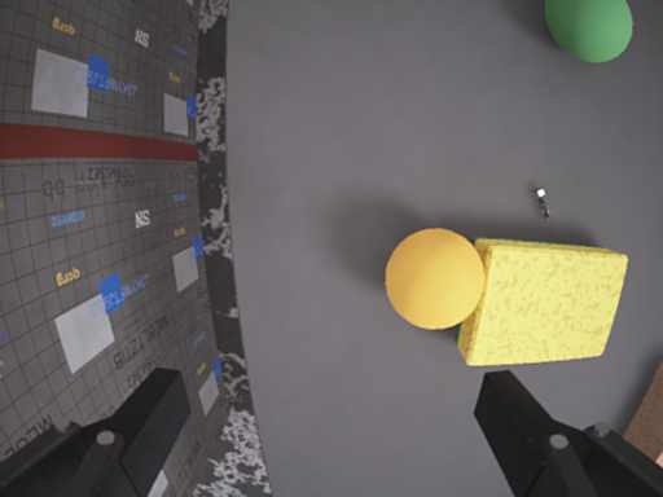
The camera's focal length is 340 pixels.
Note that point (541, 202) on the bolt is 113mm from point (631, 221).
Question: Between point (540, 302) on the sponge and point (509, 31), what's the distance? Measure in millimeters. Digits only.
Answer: 201

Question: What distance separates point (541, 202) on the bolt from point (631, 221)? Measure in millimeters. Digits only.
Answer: 113

